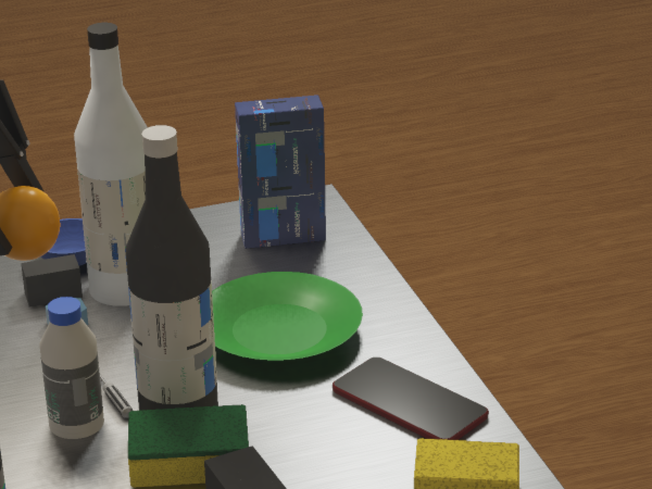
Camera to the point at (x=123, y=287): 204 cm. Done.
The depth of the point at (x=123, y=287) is 204 cm.
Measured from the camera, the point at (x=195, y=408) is 179 cm away.
